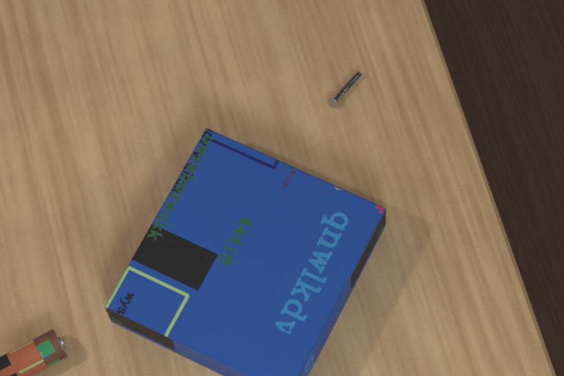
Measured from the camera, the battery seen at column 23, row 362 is 76 centimeters away.
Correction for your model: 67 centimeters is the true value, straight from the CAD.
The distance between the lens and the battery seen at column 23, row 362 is 67 centimeters.
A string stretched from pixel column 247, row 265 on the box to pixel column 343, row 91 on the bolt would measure 9.5 centimeters.
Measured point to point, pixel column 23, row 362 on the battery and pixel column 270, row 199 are 11.7 centimeters apart.
